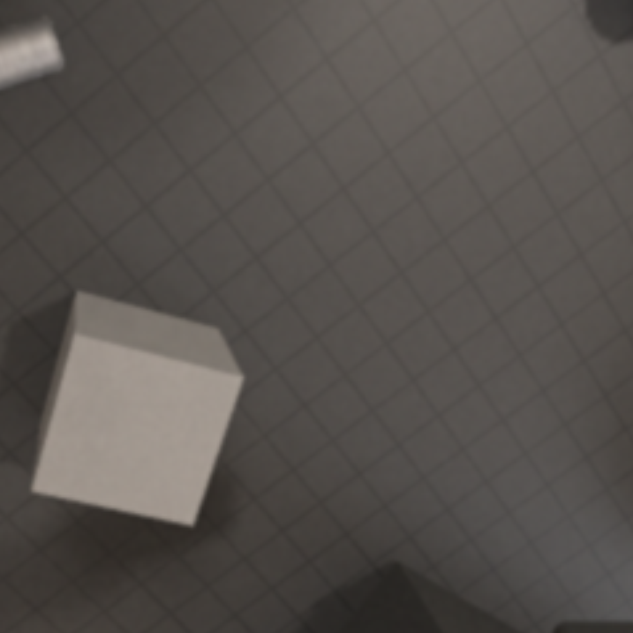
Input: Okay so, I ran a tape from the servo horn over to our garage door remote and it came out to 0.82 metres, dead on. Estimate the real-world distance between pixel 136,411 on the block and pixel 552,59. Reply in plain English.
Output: Estimated: 0.1 metres.
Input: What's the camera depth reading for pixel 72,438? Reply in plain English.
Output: 0.132 metres.
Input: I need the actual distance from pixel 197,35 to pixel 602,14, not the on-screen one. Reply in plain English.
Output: approx 0.074 metres
